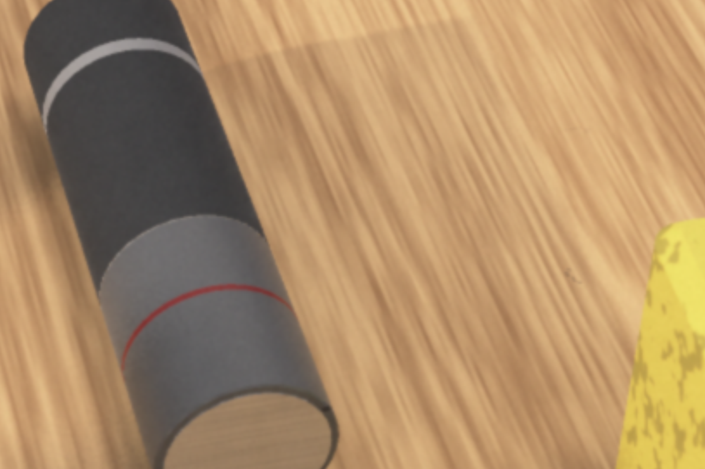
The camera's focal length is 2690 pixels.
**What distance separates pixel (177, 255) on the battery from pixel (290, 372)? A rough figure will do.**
2 centimeters

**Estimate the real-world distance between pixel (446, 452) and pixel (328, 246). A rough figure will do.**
3 centimeters

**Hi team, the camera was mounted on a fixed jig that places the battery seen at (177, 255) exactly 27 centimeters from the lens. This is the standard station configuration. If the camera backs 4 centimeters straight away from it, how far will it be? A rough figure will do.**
31 centimeters

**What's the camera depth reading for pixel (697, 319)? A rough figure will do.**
24 centimeters

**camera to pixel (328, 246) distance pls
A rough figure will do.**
30 centimeters

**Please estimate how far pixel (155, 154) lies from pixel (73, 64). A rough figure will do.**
2 centimeters

